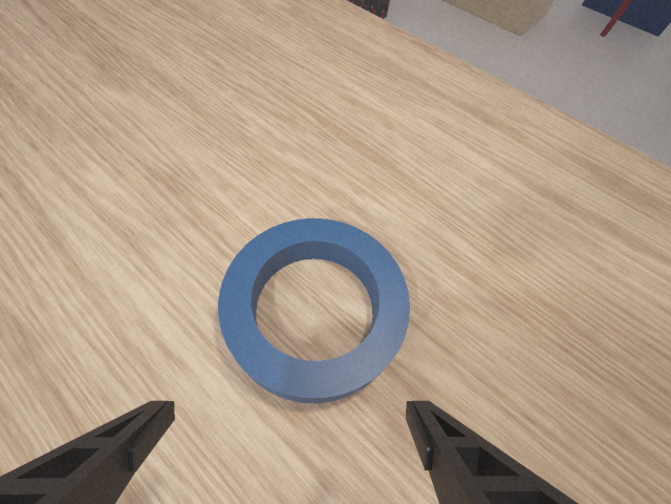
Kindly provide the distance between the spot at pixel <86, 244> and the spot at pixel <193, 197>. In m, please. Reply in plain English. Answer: Straight line: 0.077 meters.
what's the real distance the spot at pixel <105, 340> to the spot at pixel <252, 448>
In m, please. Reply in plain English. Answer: approx 0.108 meters
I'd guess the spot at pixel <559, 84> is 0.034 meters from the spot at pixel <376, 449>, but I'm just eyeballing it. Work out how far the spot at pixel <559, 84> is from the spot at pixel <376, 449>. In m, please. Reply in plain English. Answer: Roughly 2.418 meters.
